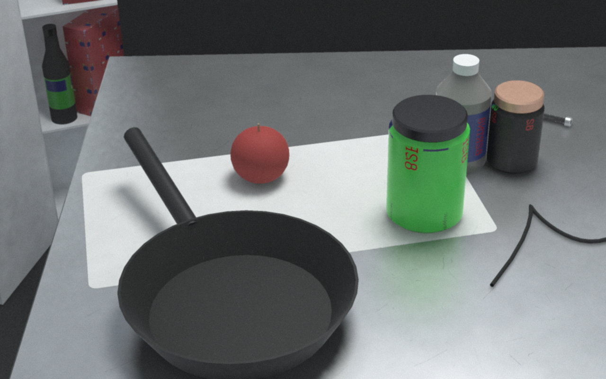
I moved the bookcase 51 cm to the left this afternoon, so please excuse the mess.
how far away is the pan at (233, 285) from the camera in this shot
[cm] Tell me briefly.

Depth: 111.3 cm.

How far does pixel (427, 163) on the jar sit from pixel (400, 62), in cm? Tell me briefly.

Around 43 cm, point to point.

